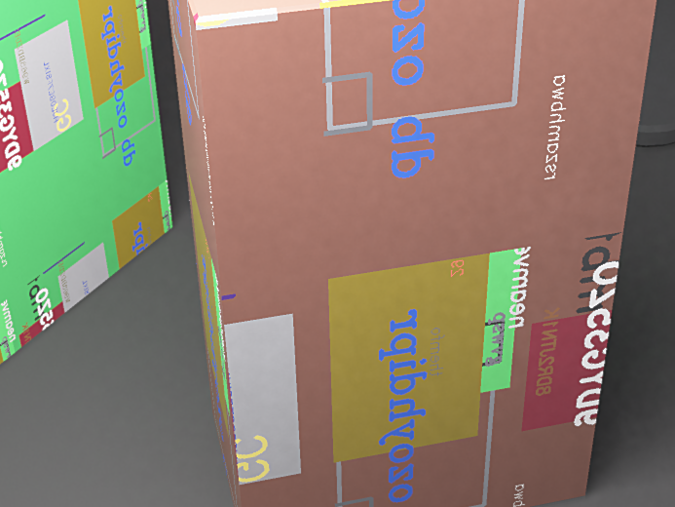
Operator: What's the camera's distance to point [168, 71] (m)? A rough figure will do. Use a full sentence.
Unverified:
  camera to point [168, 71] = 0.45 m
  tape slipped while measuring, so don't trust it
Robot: Measured from the camera, point [168, 71] is 0.56 m away.
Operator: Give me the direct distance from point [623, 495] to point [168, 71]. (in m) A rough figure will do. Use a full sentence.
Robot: A string stretched from point [623, 495] to point [168, 71] would measure 0.3 m.
